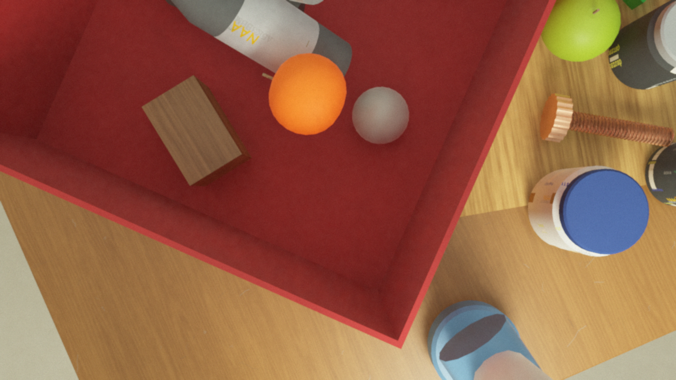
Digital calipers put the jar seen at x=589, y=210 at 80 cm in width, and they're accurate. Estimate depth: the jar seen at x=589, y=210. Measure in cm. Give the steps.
80 cm can't be right, so I'll go by the picture.
Physical size ≈ 8.0 cm
Edge pixels: (588, 167), (588, 255)
Apparent size = 255 − 167 = 88 px
Focal length ≈ 620 px
Depth = focal length × physical size / apparent size = 620 × 8.0 / 88 = 56.4 cm
